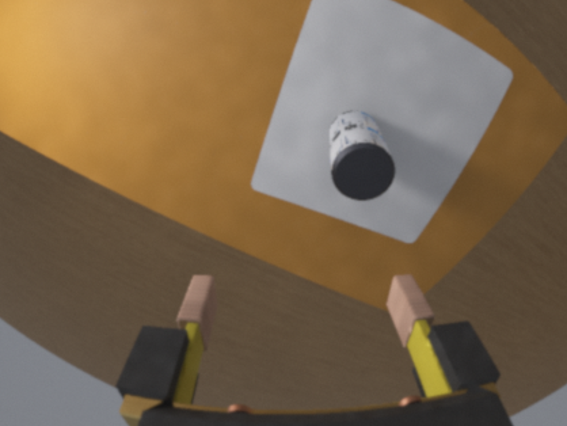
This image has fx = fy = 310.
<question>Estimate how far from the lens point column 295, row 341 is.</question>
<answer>Somewhere near 2.009 m.</answer>
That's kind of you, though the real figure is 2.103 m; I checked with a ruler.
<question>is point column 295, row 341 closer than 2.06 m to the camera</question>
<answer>no</answer>
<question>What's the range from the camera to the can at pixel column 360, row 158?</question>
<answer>It's 0.307 m away.</answer>
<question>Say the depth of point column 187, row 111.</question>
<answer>0.43 m from the camera.</answer>
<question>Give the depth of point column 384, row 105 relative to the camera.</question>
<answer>0.393 m from the camera.</answer>
